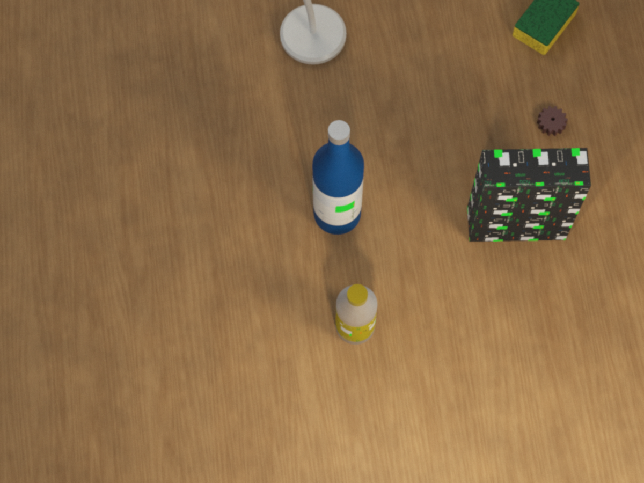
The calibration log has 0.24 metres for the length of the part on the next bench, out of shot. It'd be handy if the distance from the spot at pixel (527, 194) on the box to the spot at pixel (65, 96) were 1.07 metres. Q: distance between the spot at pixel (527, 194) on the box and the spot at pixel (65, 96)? Roughly 0.79 metres in a straight line.
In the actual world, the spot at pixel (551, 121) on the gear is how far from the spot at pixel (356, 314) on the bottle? ~0.5 metres
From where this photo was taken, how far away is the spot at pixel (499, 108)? Around 2.16 metres.
